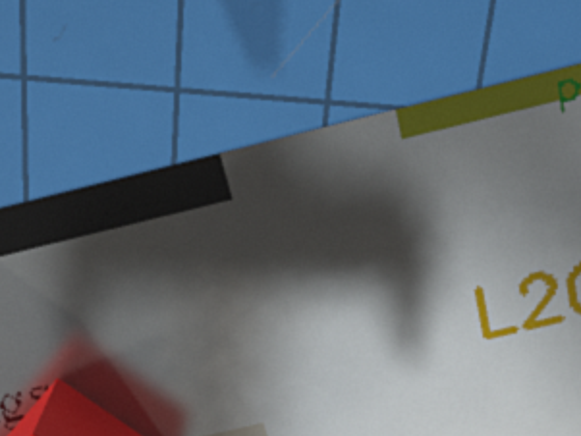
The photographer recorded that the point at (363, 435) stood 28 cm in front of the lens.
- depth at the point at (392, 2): 24 cm
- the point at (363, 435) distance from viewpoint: 28 cm
